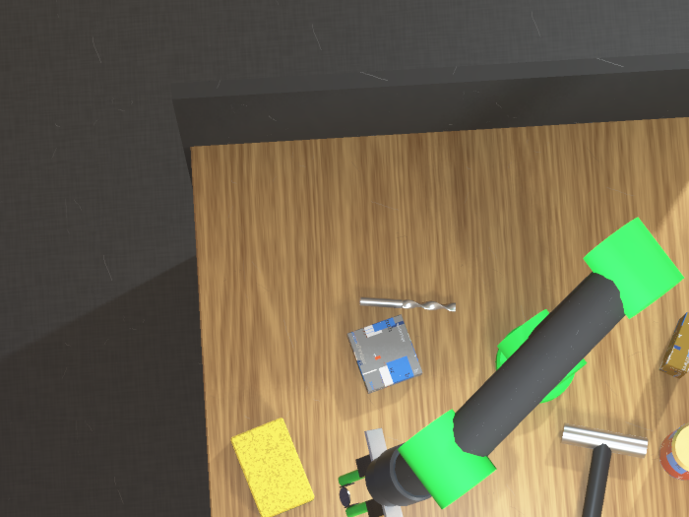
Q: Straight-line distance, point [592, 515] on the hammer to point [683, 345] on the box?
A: About 25 cm apart.
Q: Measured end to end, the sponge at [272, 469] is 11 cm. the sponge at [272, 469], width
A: 7 cm wide.
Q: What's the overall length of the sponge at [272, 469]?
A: 11 cm end to end.
